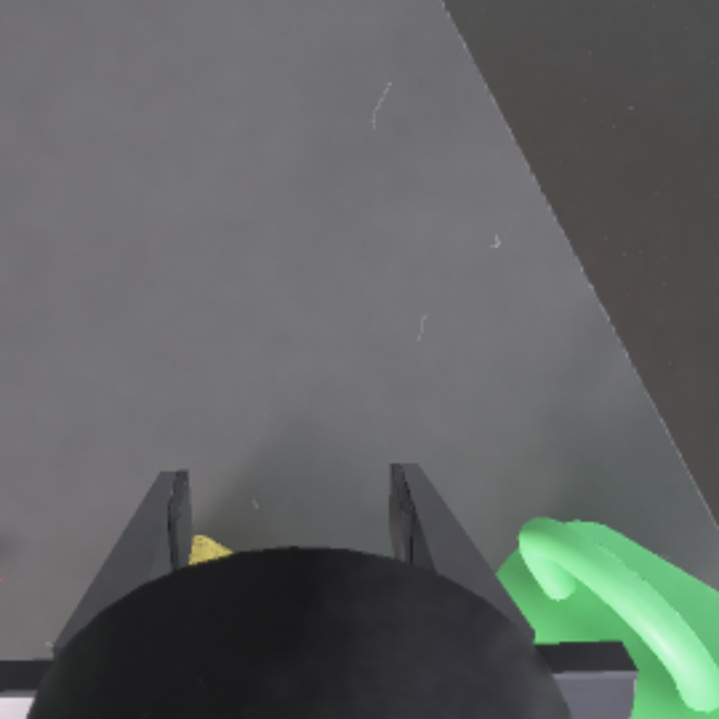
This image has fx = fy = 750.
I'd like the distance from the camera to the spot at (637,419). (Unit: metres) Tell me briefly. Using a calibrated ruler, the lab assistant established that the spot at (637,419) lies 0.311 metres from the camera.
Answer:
0.311 metres, going by the figure you gave.
